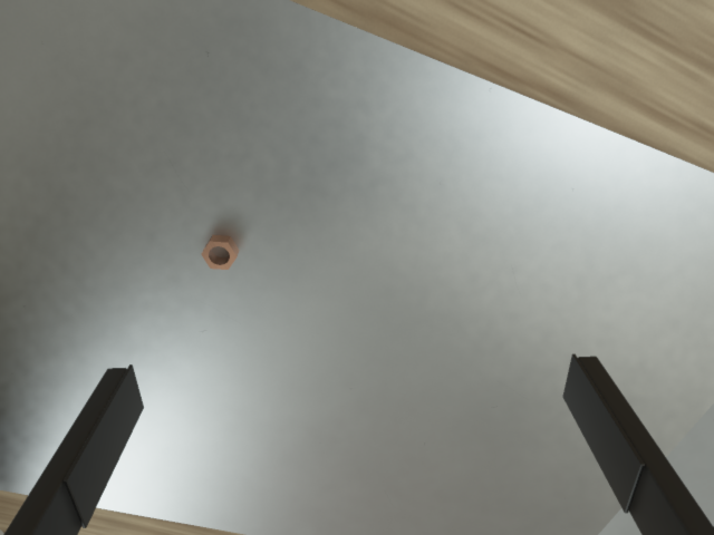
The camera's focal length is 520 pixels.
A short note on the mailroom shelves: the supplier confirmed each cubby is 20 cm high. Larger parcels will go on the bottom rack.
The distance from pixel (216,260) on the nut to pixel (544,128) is 14 cm.
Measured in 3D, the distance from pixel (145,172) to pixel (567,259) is 18 cm.
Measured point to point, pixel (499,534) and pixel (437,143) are 25 cm apart.
